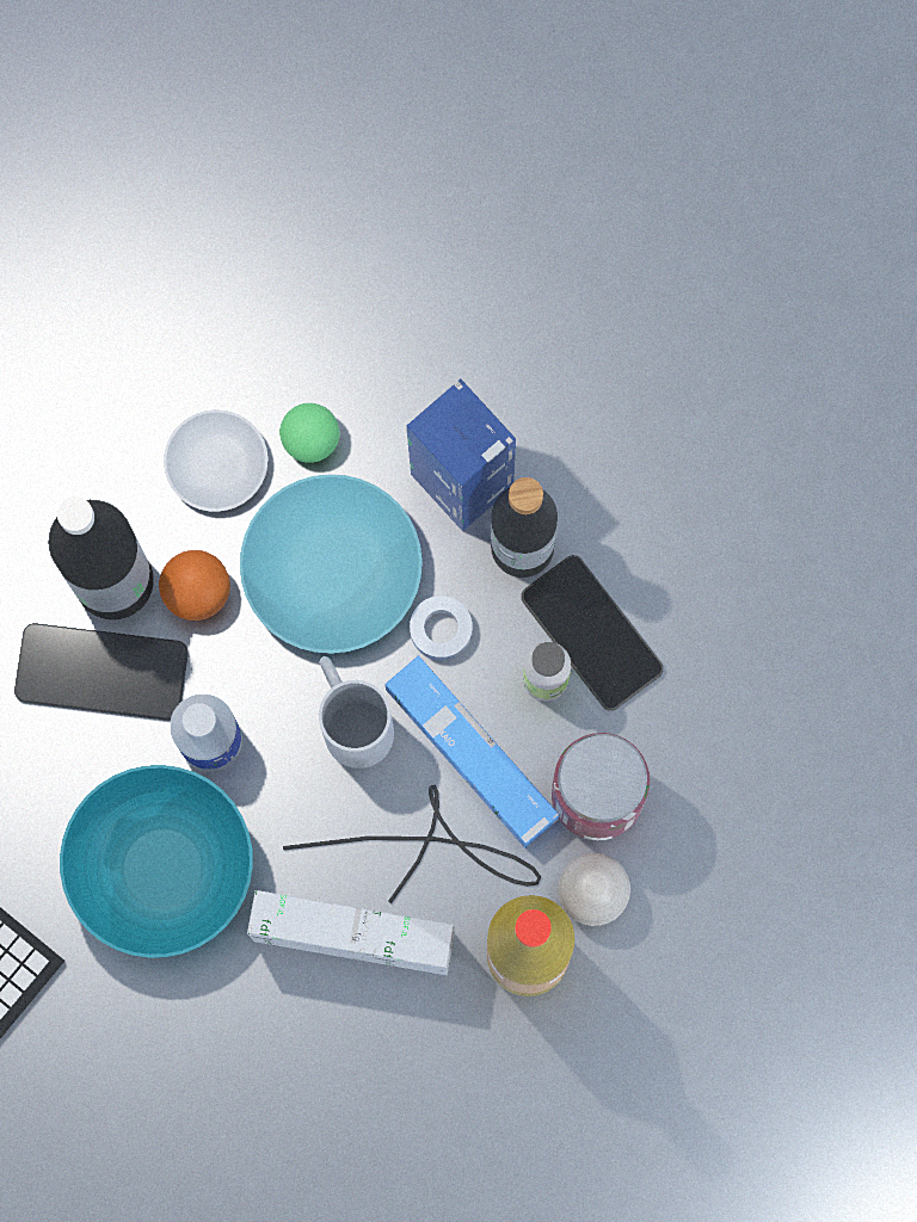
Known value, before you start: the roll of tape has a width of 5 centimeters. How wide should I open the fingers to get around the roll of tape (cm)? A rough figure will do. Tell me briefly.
5 centimeters wide.
